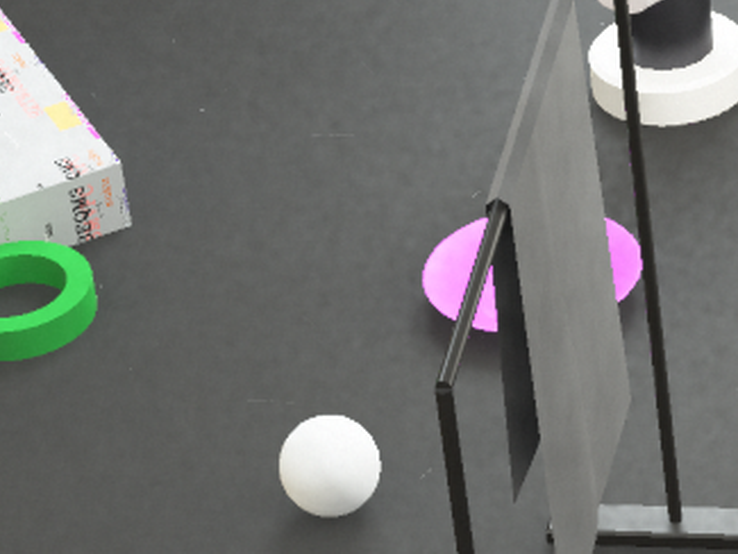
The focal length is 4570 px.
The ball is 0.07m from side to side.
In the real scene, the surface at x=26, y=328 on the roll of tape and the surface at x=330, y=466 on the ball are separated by 0.35m, point to point.
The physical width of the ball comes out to 0.07m.
